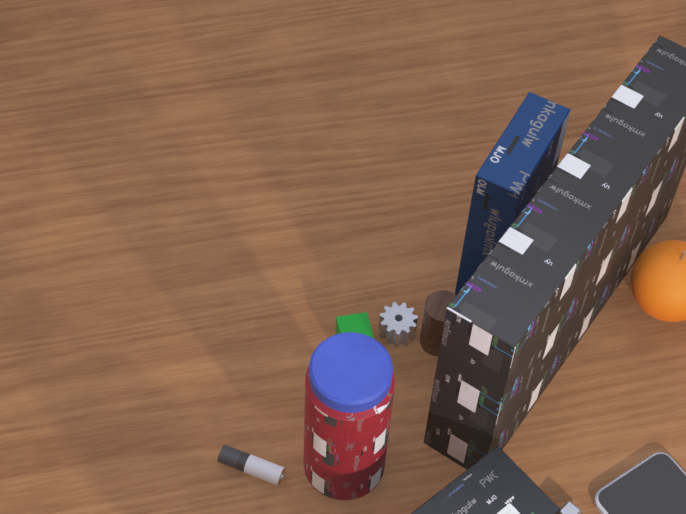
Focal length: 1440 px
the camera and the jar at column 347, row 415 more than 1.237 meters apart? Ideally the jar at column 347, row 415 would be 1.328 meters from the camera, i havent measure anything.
no
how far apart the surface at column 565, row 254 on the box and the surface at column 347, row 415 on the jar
0.183 meters
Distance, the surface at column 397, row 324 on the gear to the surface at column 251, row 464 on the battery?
0.165 meters
